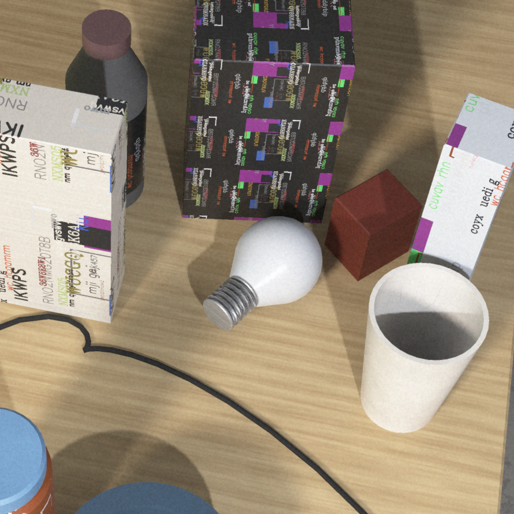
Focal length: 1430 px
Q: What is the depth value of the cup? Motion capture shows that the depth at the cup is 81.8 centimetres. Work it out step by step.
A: Depth ≈ 81.8 cm (from the question)
No estimate is needed, so the answer is 81.8 cm.
